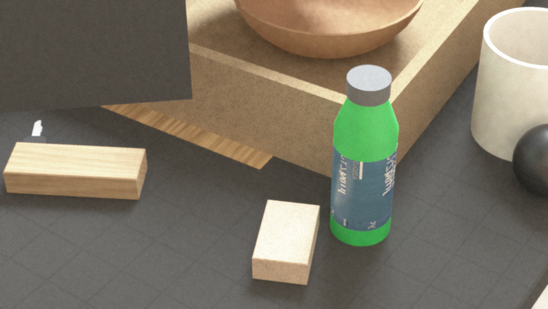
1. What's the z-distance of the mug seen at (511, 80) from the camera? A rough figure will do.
Estimated at 80 centimeters.
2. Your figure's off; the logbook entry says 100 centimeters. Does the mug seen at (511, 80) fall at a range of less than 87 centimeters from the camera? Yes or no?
no
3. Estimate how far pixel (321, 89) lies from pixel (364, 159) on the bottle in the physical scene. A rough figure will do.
Straight line: 12 centimeters.
